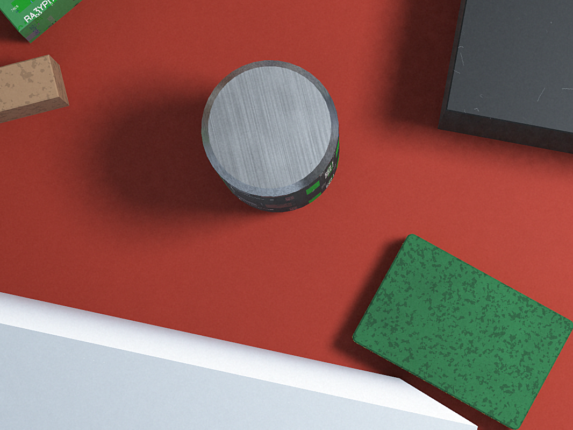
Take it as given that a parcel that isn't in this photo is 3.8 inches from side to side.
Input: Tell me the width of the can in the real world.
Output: That'd be about 2.9 inches.
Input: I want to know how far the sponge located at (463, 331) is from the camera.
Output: It's about 36.7 inches away.
